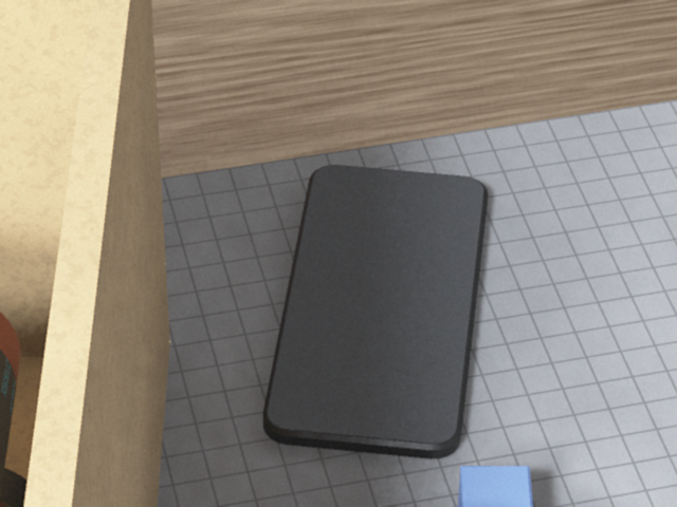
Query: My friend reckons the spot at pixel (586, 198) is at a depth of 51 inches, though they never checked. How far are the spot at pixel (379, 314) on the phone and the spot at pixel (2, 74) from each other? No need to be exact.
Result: 8 inches.
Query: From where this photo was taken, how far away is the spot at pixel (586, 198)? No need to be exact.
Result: 39 inches.
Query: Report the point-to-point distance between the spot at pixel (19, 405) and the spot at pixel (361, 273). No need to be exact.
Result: 6 inches.
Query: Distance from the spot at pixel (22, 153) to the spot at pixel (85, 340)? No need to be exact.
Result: 9 inches.
